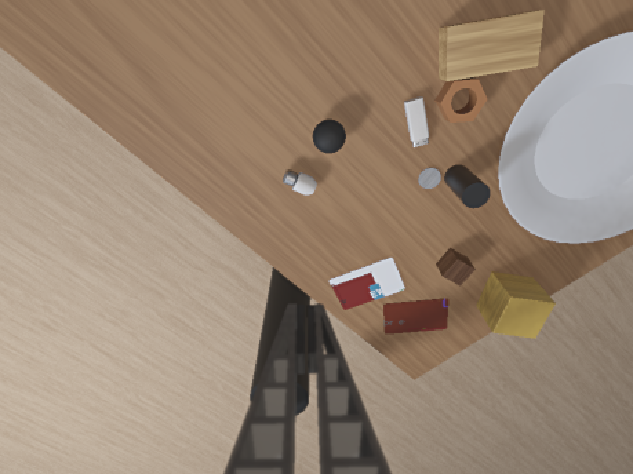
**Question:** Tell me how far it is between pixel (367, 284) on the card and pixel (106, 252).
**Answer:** 1014 mm

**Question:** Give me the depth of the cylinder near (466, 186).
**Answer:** 367 mm

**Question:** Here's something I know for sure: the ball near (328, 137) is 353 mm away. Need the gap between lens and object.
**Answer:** 353 mm

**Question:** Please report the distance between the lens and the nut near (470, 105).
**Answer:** 361 mm

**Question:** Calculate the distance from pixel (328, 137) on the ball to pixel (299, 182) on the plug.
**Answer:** 58 mm

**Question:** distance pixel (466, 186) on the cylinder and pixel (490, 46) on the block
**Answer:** 121 mm

